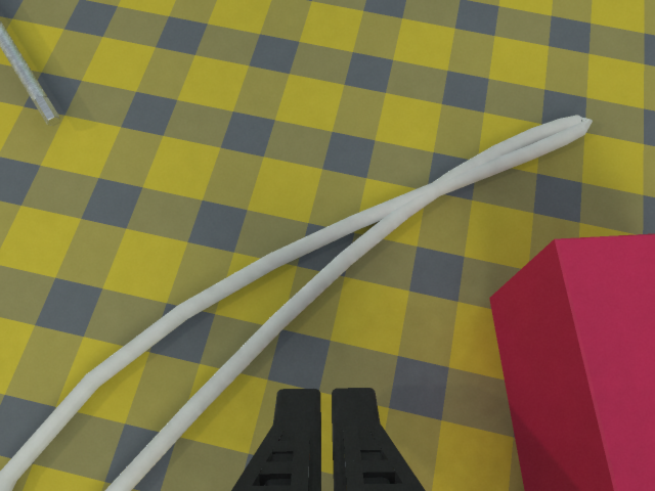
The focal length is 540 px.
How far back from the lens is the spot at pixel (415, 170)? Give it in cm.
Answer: 18.3
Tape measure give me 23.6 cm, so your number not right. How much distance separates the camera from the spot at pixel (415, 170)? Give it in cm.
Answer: 23.6
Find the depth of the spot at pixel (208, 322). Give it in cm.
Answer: 20.9
